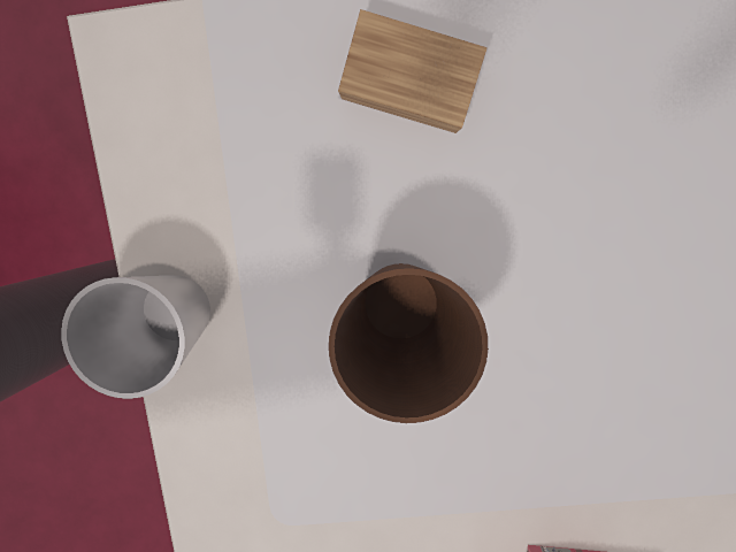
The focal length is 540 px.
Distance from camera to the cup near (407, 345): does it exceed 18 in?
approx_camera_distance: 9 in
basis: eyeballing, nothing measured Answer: no
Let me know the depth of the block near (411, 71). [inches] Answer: 12.8 in
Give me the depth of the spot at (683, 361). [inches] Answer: 14.9 in
